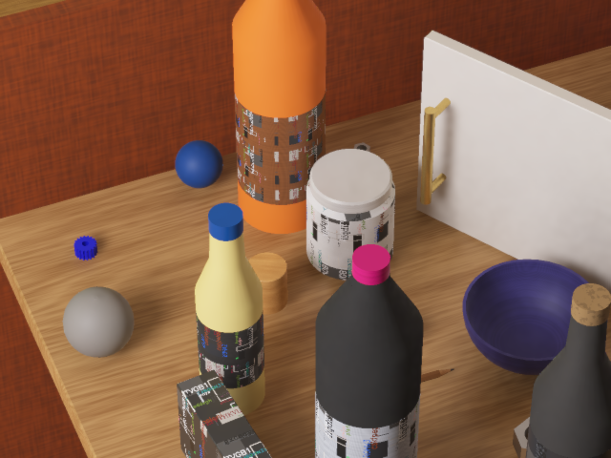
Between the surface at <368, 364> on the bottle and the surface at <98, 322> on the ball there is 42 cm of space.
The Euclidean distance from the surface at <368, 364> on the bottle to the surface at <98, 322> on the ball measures 42 cm.
